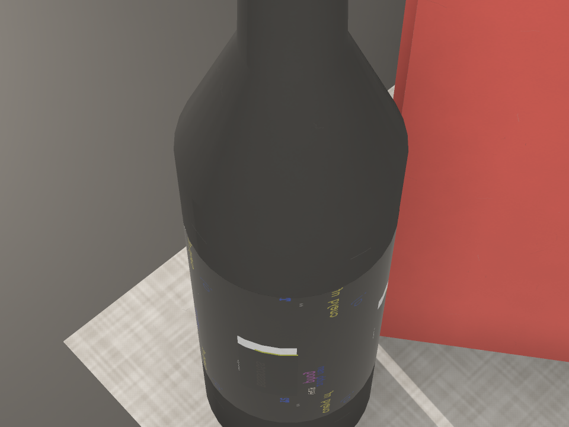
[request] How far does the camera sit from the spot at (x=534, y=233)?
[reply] 46.3 cm
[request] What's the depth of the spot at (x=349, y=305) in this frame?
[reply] 41.7 cm
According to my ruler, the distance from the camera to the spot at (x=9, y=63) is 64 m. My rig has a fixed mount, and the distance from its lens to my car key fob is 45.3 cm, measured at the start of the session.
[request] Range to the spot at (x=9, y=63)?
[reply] I think there's been a mix-up: it looks like 64.2 cm, not 64 m.
